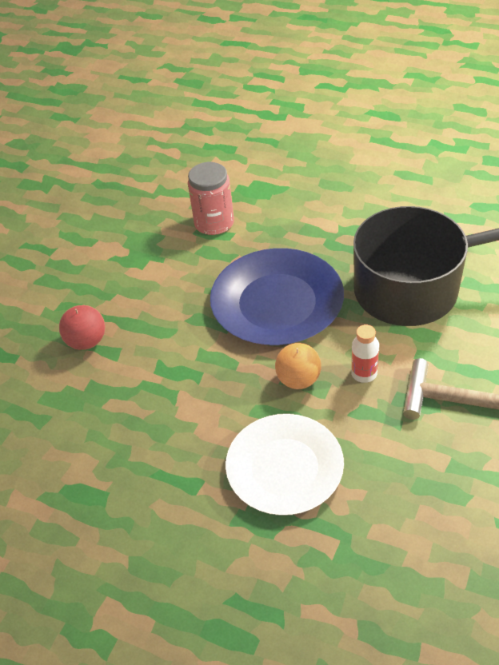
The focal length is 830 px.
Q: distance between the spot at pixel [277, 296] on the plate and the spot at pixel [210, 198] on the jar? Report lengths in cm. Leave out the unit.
23.9
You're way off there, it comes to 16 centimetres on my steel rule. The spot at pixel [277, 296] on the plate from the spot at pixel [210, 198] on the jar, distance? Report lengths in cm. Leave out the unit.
16
